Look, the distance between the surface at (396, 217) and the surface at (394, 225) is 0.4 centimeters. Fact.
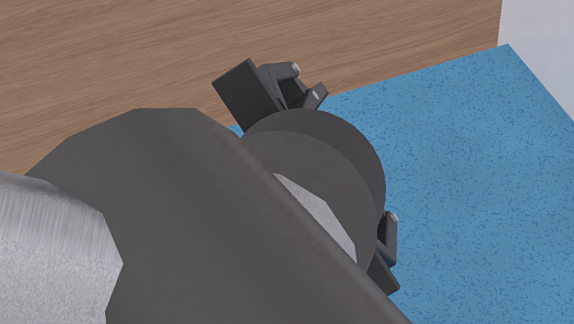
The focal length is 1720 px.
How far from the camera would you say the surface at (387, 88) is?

90.4 centimeters

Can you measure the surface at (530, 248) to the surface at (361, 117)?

12.1 centimeters

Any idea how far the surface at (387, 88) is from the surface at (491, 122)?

5.9 centimeters

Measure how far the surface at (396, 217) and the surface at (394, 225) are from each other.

0.4 centimeters

